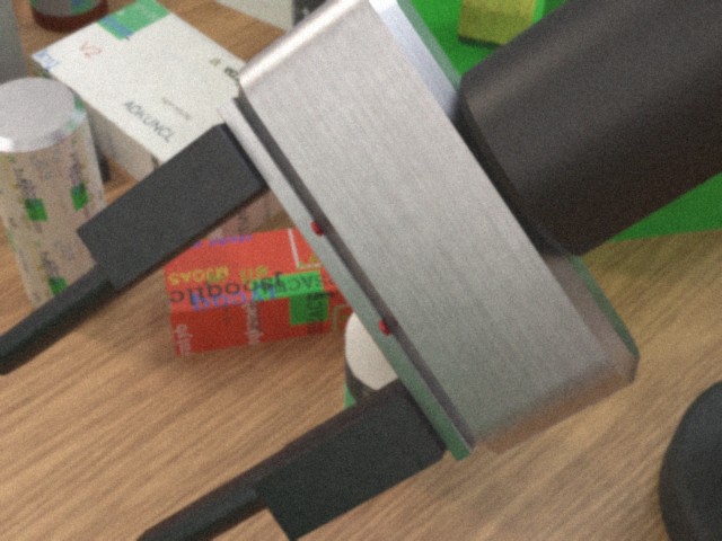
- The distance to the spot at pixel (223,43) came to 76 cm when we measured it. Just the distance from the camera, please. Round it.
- 76 cm
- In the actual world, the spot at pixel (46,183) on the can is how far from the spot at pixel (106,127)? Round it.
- roughly 15 cm
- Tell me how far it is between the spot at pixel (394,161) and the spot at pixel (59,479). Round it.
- roughly 32 cm
